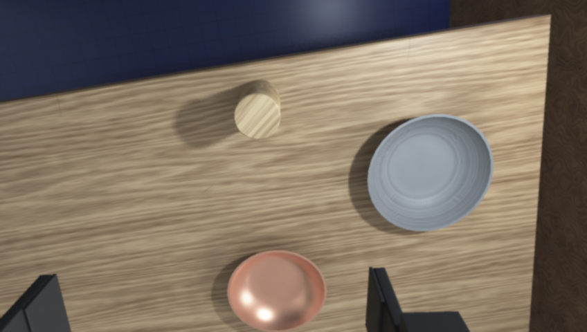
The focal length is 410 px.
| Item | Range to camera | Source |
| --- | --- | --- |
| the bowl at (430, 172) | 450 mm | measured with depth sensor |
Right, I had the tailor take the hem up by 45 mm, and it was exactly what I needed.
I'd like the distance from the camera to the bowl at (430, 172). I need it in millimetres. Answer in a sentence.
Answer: That's 450mm.
